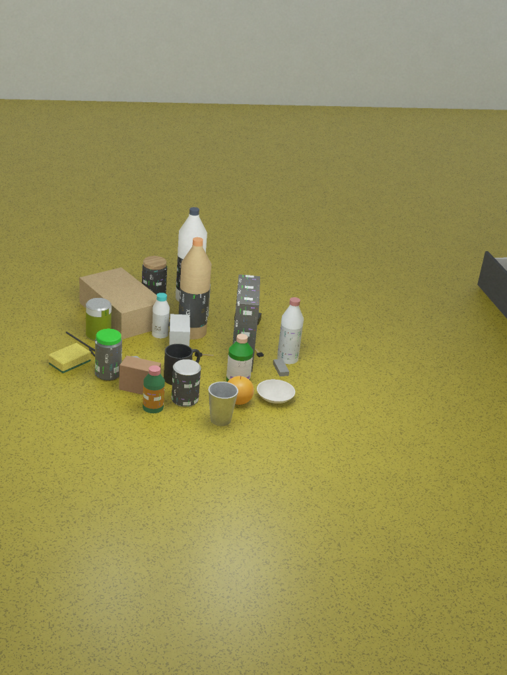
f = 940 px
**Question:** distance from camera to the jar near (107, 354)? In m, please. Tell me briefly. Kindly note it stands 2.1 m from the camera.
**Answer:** It's 2.1 m away.

